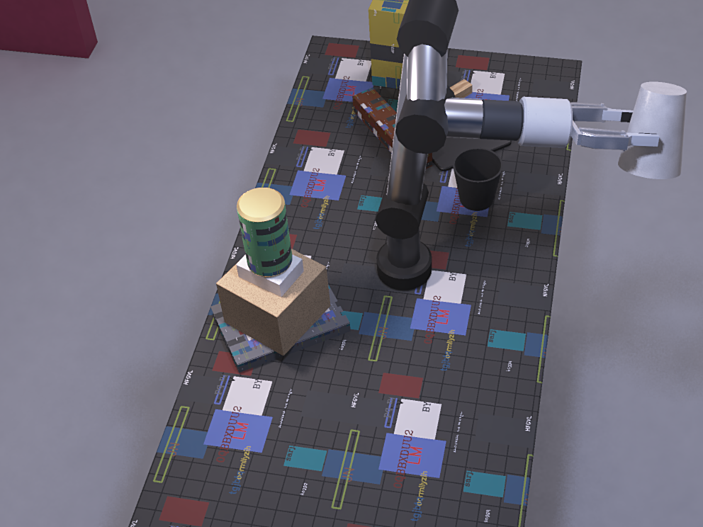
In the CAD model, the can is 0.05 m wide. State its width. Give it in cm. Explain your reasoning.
Actual size ≈ 5.0 cm (your figure)
No estimate is needed, so the answer is 5.0 cm.
